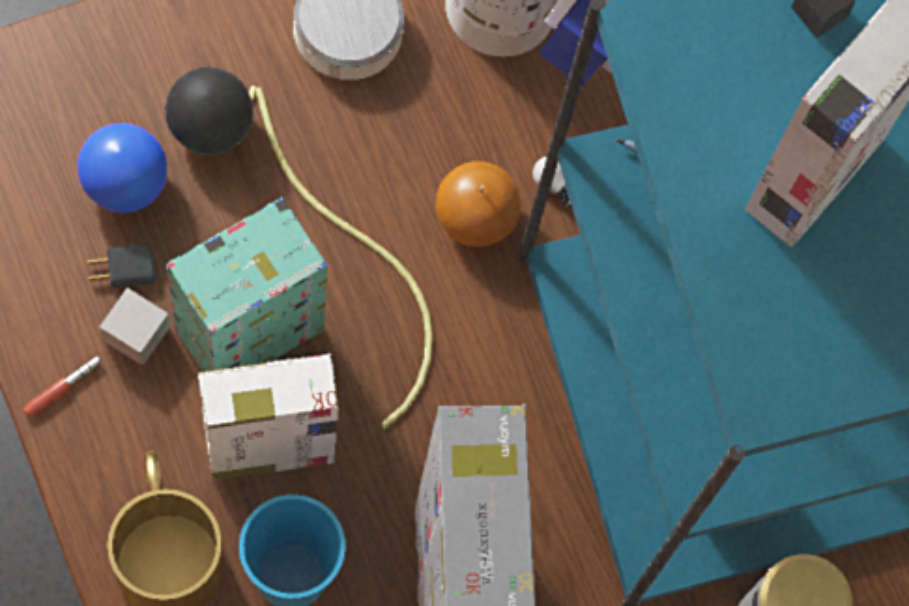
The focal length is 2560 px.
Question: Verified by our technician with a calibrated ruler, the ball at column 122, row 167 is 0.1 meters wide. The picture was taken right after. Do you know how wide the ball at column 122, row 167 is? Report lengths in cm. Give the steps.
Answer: Actual size = 10.0 cm (as stated)
No estimate is needed, so the answer is 10.0 cm.
